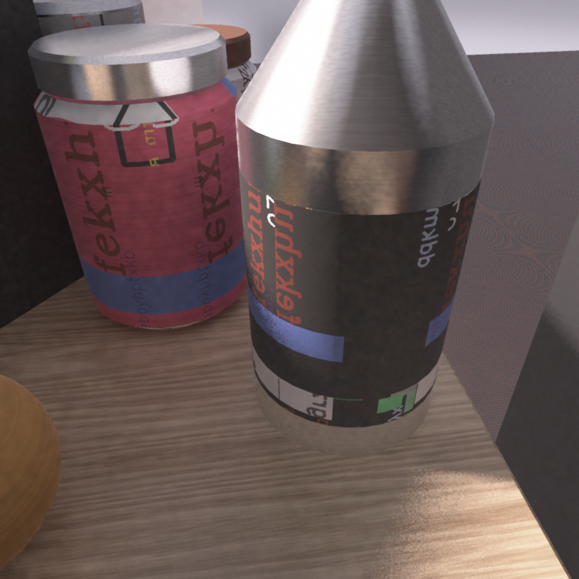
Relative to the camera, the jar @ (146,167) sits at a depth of 177 mm.
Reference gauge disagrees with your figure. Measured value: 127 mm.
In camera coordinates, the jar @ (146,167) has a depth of 127 mm.
